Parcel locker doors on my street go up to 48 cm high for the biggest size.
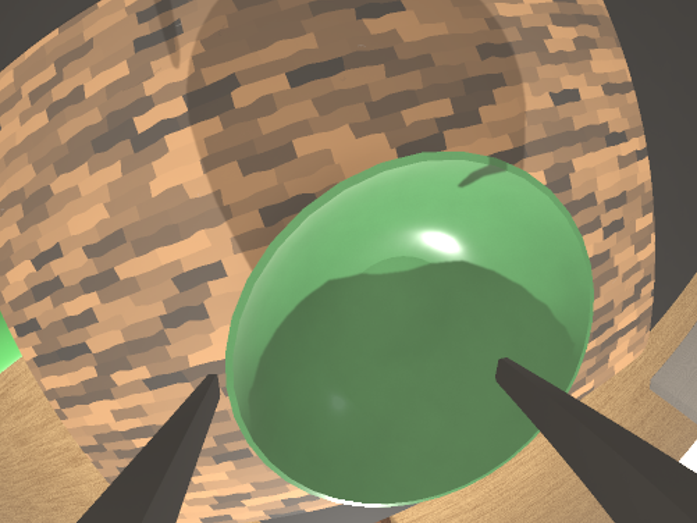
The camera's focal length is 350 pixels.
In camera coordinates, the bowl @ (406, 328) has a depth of 20.1 cm.
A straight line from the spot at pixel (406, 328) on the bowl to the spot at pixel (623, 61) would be 28.3 cm long.
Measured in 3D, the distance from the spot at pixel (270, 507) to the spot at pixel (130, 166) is 27.2 cm.
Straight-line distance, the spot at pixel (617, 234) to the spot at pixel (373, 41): 23.1 cm.
